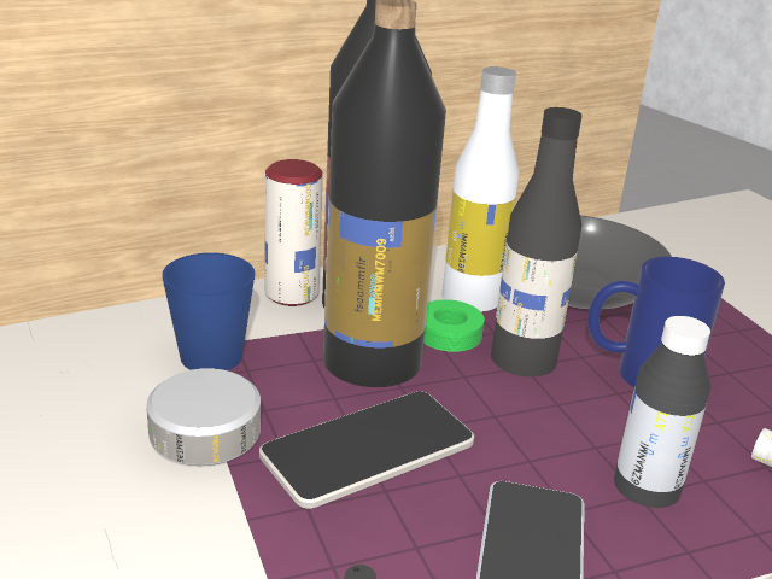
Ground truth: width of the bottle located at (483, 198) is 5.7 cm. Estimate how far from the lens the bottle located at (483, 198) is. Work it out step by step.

Actual span ≈ 5.7 cm (from the question)
Edge pixels: (454, 183), (515, 192)
Span in pixels = √((515 - 454)² + (192 - 183)²) = 62 px
Focal length ≈ 940 px
Distance = focal length × actual span / span in pixels = 940 × 5.7 / 62 = 86.4 cm
